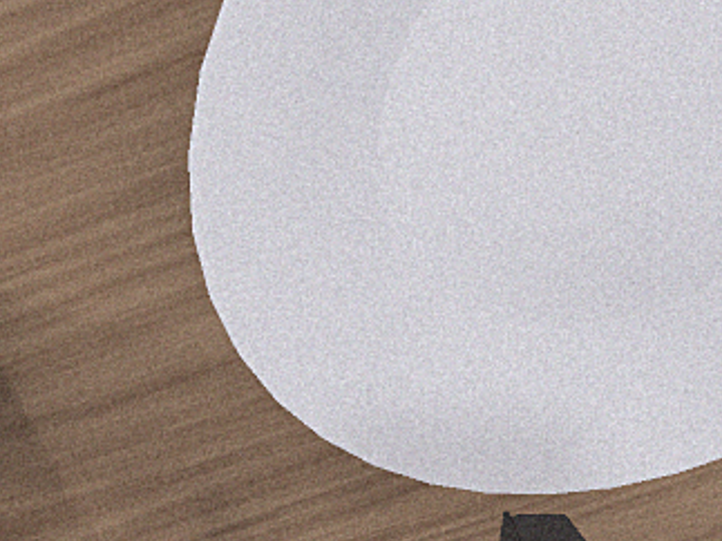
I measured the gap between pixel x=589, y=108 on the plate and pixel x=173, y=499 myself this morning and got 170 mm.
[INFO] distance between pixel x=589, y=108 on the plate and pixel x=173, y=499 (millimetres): 170
